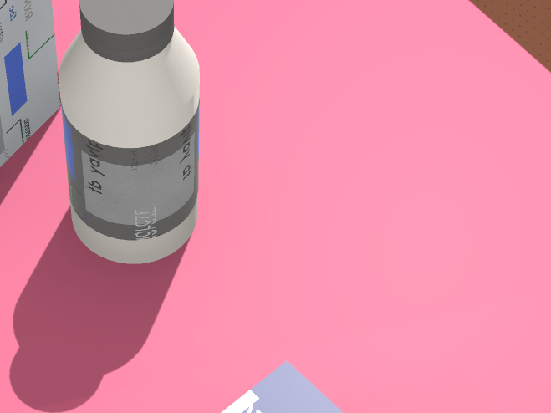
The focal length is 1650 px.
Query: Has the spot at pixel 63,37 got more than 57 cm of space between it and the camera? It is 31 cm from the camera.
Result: No.
